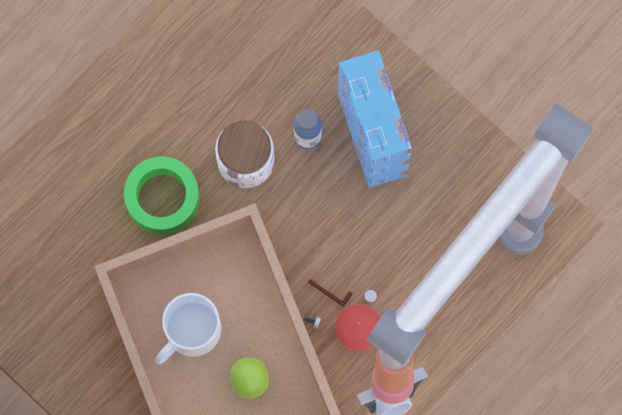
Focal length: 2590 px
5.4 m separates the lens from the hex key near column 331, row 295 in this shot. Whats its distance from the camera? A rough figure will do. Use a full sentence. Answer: In camera coordinates, the hex key near column 331, row 295 has a depth of 5.4 m.
